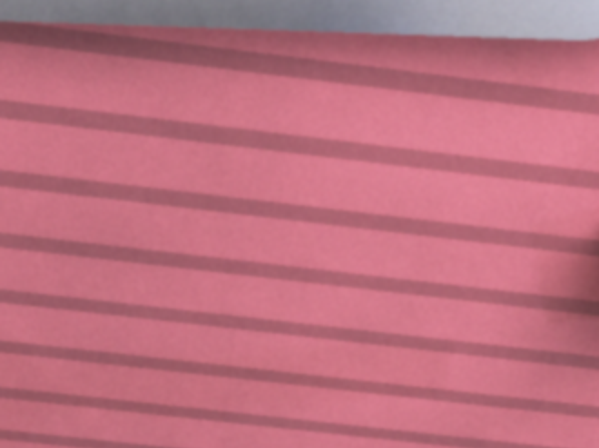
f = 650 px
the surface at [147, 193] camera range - 13.5 centimeters
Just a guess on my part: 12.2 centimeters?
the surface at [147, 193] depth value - 13.5 centimeters
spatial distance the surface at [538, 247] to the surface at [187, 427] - 9.5 centimeters
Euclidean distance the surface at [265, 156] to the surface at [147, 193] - 2.6 centimeters
